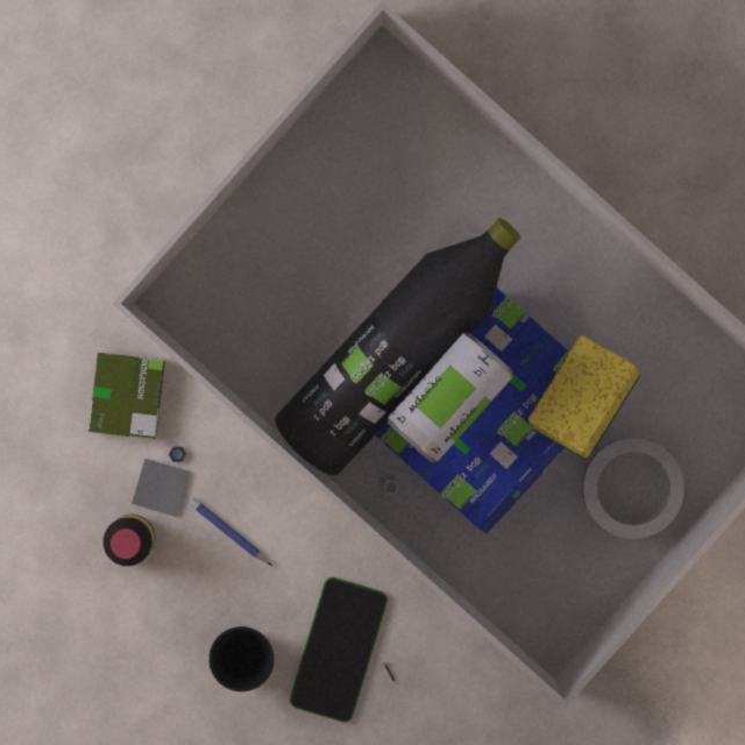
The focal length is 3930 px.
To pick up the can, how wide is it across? 0.06 m.
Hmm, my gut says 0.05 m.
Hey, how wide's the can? 0.06 m.
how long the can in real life 0.12 m.
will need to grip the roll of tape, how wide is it 0.11 m.
